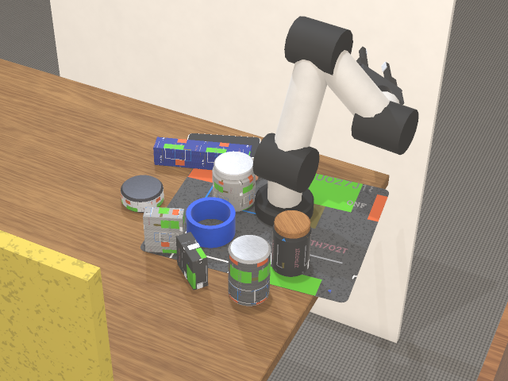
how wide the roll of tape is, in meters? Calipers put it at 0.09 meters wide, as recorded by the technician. 0.09 meters
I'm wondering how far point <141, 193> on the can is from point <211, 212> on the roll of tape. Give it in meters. Straight line: 0.14 meters.
